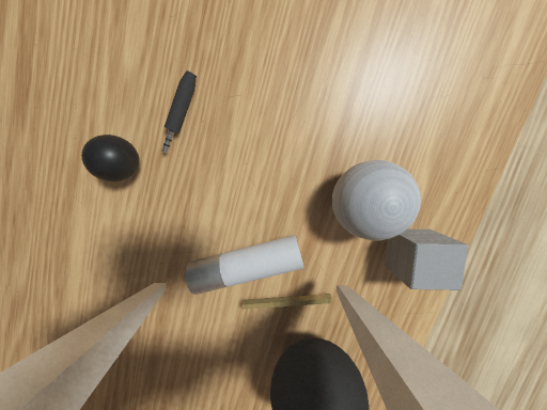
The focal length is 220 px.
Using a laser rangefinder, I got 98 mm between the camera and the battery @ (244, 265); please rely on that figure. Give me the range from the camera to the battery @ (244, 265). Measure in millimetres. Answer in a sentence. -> Relative to the camera, the battery @ (244, 265) sits at a depth of 98 mm.
